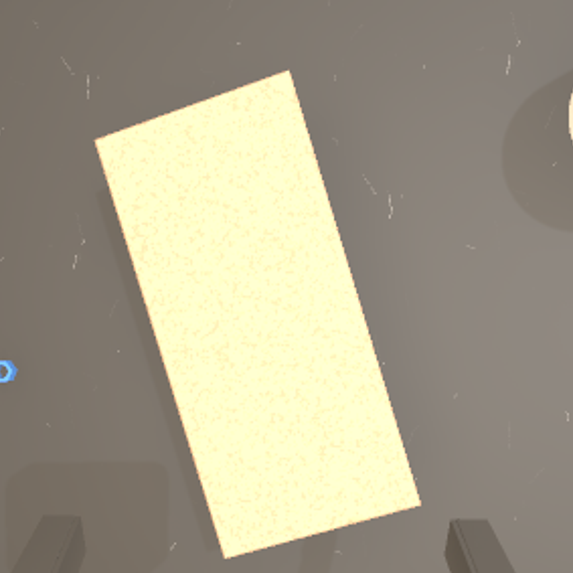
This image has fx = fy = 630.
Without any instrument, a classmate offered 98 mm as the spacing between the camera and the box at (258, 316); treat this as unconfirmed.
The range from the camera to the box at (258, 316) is 242 mm.
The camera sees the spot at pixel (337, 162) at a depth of 296 mm.
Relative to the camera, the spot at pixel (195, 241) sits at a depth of 247 mm.
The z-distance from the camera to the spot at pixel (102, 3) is 312 mm.
